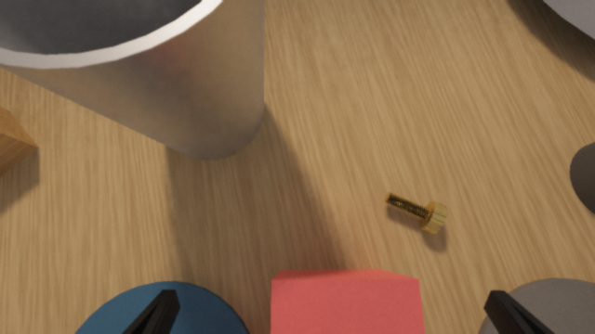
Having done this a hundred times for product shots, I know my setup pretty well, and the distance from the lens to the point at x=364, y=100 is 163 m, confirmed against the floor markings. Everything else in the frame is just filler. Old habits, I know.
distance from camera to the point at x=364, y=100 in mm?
163 m can't be right. It looks like about 163 millimeters.

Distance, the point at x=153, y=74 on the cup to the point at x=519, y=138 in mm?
About 175 millimeters.

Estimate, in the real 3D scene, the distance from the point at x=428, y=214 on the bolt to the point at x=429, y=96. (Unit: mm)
About 68 millimeters.

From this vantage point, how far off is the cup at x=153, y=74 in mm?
About 65 millimeters.

